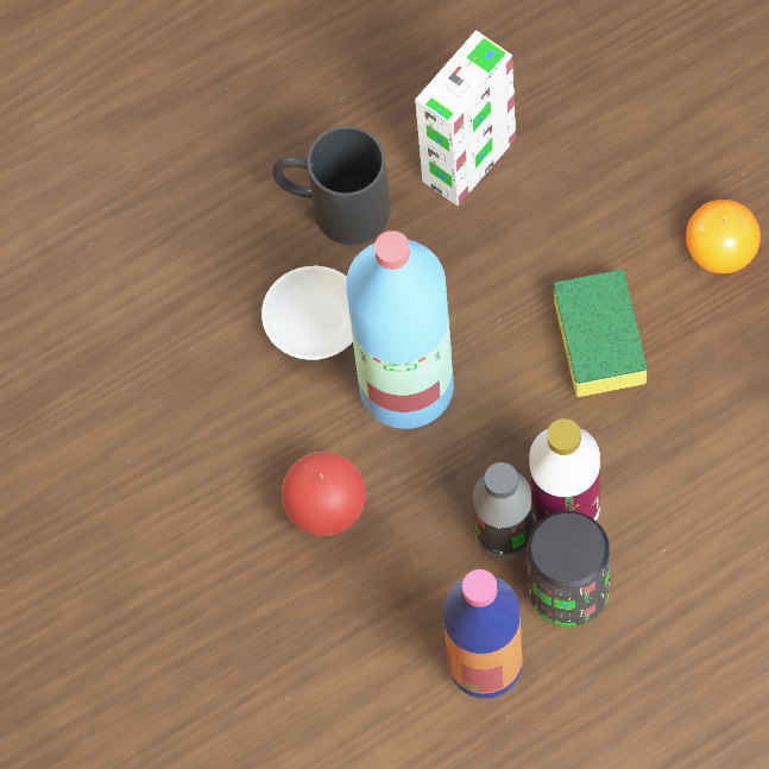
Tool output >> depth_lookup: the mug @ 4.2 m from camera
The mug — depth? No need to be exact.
4.2 m
